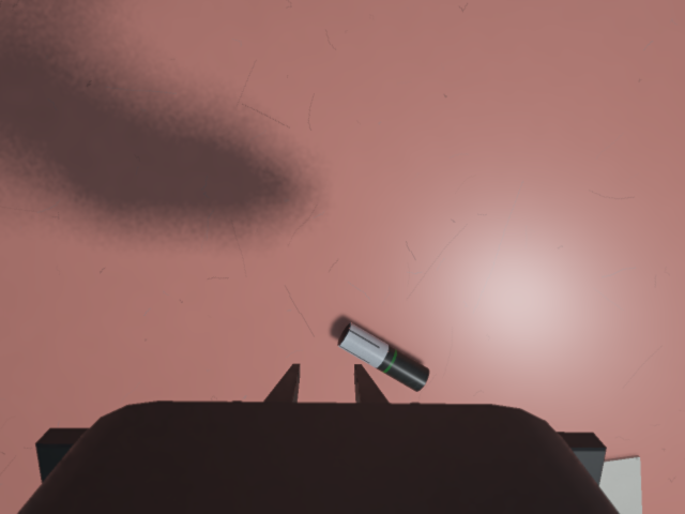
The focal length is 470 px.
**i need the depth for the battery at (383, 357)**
That's 0.243 metres.

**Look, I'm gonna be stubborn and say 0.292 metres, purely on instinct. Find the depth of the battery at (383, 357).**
Looks like 0.243 metres.

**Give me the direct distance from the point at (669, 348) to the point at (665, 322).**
Around 0.015 metres, point to point.

